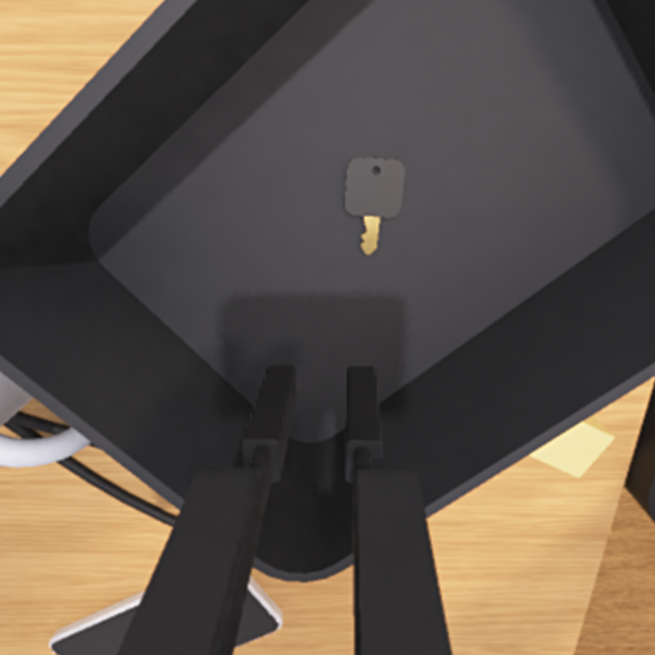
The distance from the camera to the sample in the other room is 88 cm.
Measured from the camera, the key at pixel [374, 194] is 19.4 cm away.
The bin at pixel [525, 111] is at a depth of 18.2 cm.
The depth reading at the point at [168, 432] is 18.2 cm.
